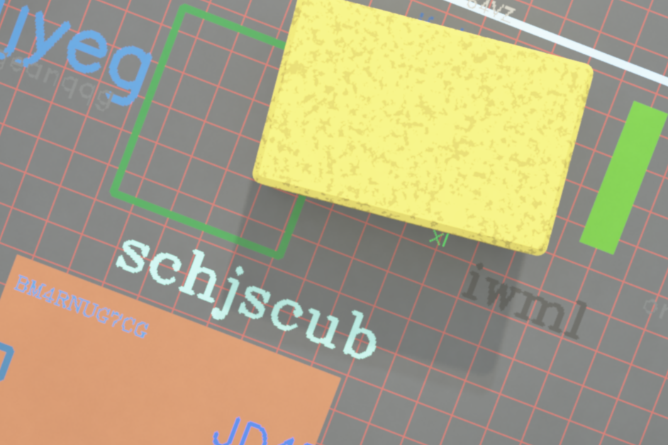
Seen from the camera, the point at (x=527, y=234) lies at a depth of 22 centimeters.
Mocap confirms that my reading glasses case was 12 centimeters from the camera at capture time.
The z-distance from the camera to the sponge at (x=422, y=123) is 22 centimeters.
